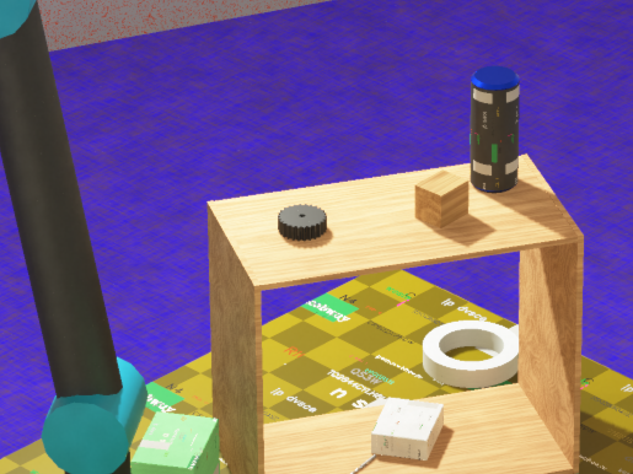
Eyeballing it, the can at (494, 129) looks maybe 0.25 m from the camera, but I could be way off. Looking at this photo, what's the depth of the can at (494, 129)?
It's roughly 4.92 m from the lens.

